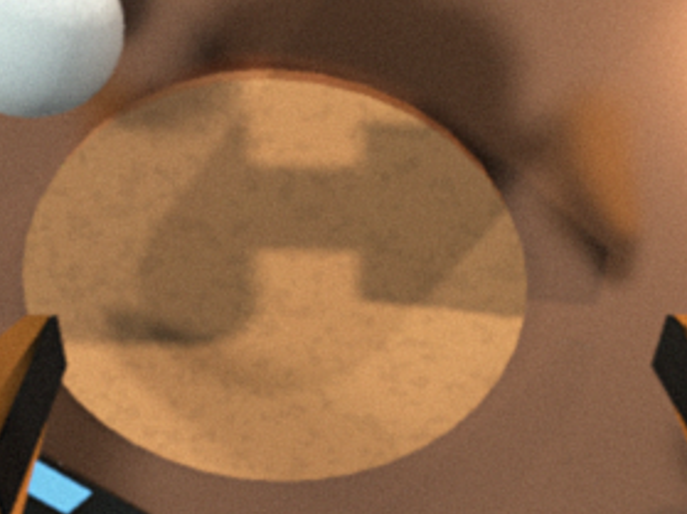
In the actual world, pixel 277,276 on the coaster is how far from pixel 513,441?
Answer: Roughly 6.3 cm.
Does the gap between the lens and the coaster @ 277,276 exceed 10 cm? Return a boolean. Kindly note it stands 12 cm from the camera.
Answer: True
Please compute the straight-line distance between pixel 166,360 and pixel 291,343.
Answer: Roughly 2.3 cm.
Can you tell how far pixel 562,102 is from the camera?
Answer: Roughly 10.8 cm.
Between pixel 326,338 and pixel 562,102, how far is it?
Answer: Roughly 5.5 cm.
